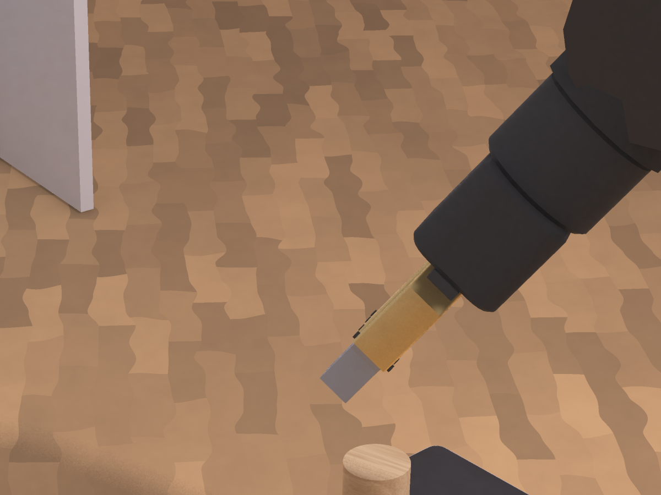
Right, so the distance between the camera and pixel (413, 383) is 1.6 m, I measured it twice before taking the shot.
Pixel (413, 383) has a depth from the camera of 1.6 m.
